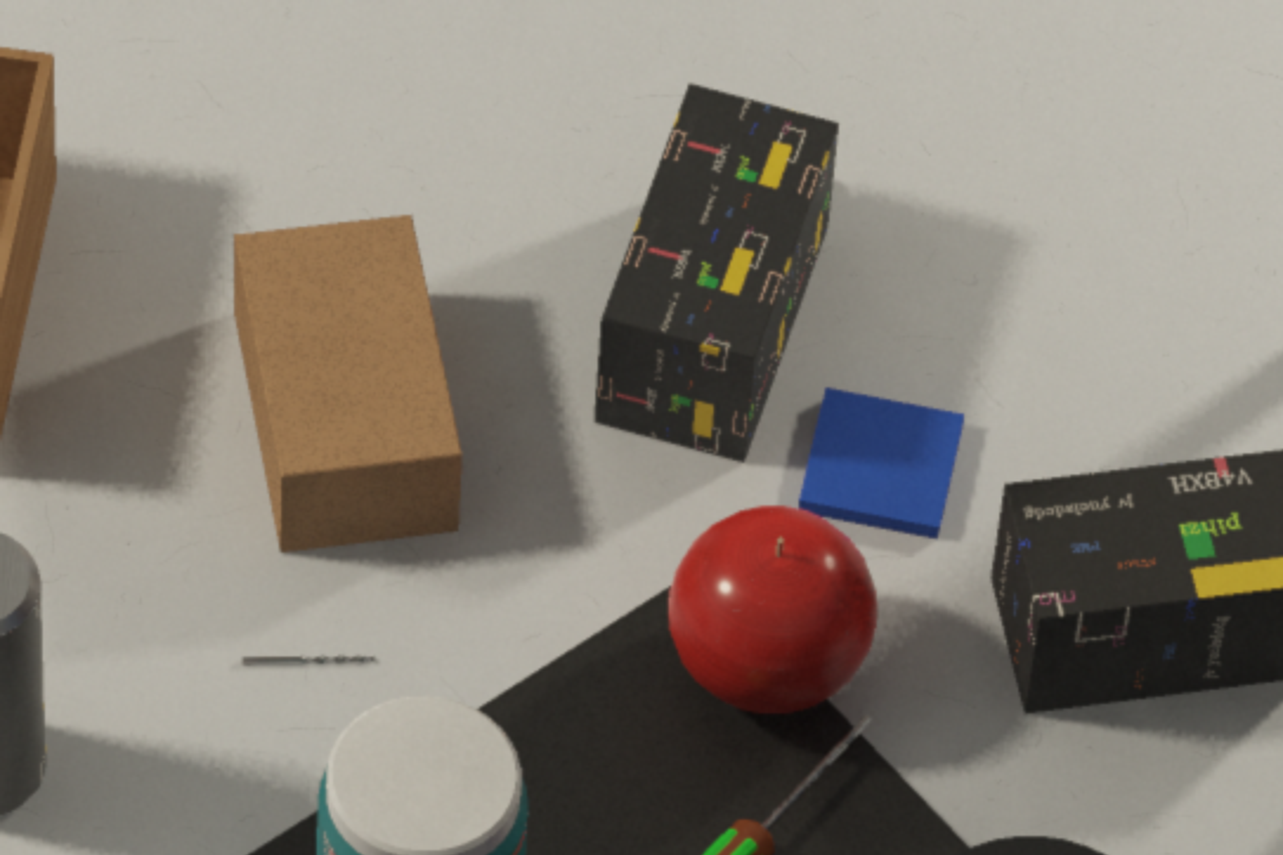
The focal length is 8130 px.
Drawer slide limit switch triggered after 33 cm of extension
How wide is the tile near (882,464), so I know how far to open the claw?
6 cm
